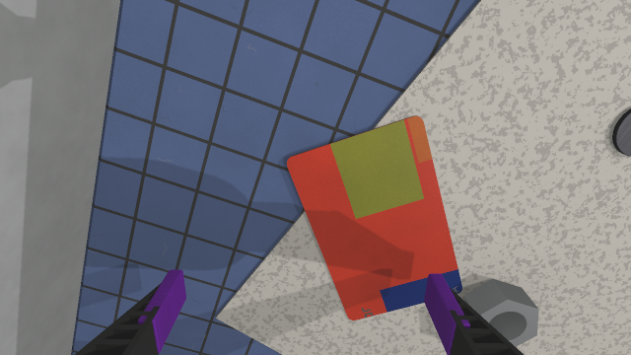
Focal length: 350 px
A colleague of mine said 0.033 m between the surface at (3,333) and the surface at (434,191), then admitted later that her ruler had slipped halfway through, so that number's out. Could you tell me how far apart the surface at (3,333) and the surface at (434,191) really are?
0.667 m

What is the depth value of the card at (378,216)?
0.145 m

